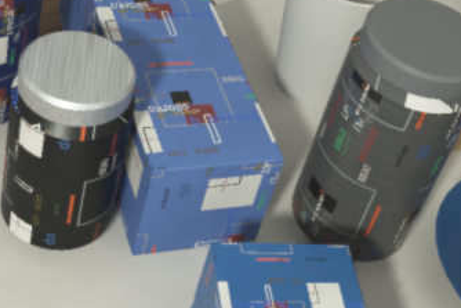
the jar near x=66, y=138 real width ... 5.8 cm
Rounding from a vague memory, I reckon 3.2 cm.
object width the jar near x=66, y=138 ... 5.8 cm
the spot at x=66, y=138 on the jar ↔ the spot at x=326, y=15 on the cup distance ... 20.1 cm
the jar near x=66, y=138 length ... 11.7 cm
